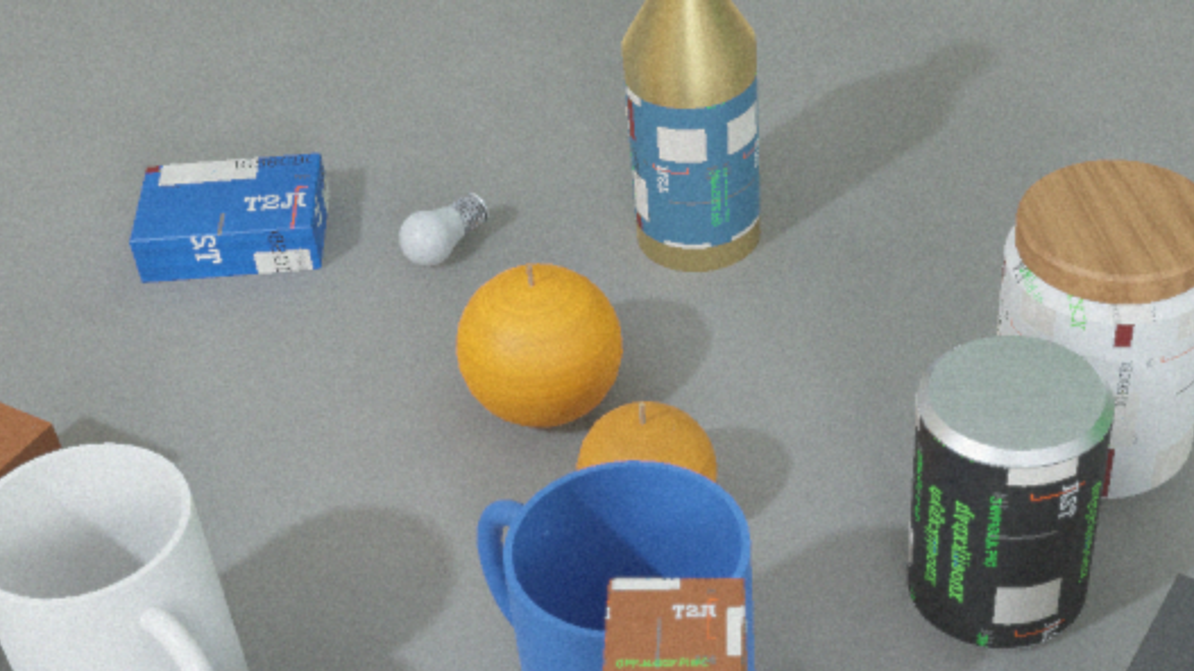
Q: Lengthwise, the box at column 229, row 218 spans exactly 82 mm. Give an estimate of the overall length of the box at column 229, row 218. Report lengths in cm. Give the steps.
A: Real size = 8.2 cm (as stated)
There's nothing to calculate: the length is 8.2 cm.
